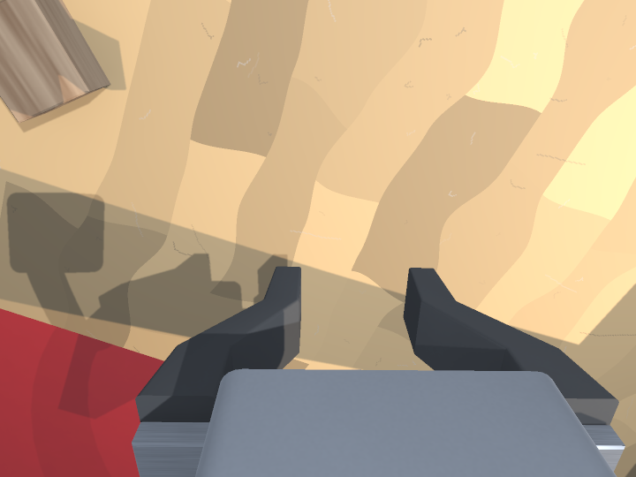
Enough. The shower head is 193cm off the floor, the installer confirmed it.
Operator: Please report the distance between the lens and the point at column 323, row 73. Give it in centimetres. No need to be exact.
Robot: 24cm.
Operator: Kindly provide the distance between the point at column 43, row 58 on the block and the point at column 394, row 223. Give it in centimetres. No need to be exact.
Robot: 20cm.
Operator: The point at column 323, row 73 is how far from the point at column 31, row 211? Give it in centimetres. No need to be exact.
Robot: 19cm.
